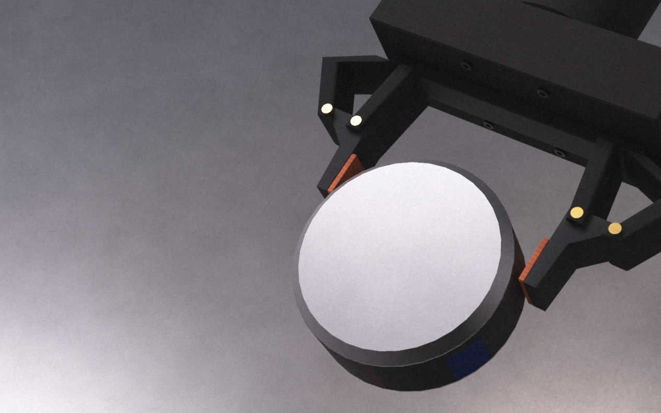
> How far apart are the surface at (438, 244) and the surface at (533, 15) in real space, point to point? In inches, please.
3.8 in
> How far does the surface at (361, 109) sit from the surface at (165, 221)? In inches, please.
16.9 in
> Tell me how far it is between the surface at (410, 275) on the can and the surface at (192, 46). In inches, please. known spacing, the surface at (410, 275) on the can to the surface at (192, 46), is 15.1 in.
15.1 in
